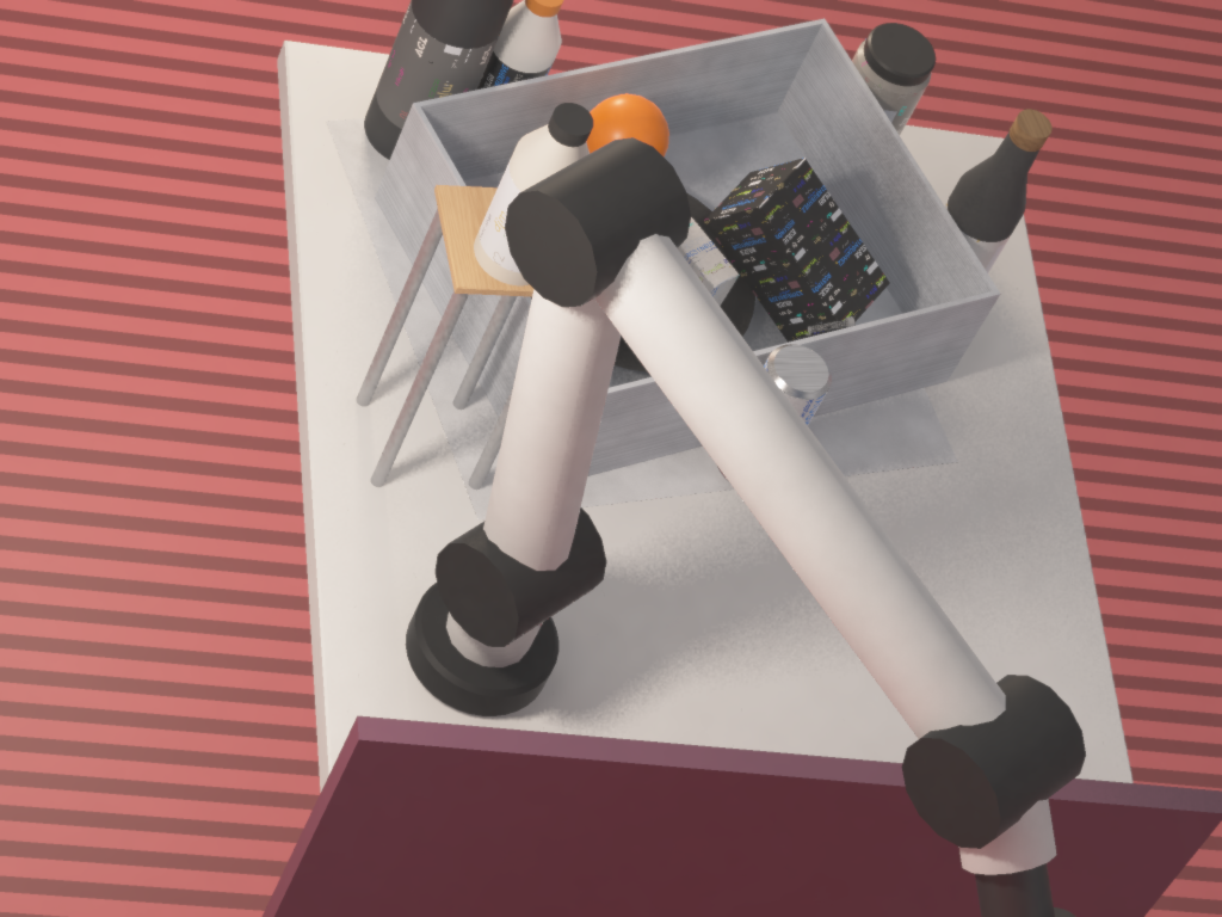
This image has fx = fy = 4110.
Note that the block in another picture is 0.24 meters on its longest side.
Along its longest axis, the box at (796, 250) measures 0.14 meters.
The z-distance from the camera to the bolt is 3.32 meters.
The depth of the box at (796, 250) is 3.3 meters.
